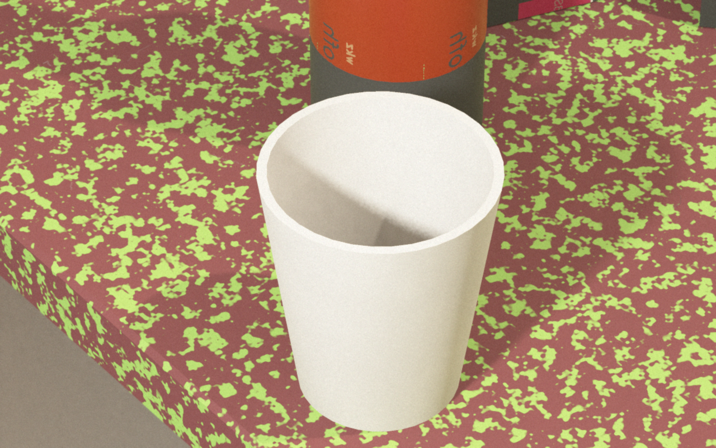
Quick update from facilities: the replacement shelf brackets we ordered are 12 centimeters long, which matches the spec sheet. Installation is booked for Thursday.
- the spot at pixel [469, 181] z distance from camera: 81.8 centimeters
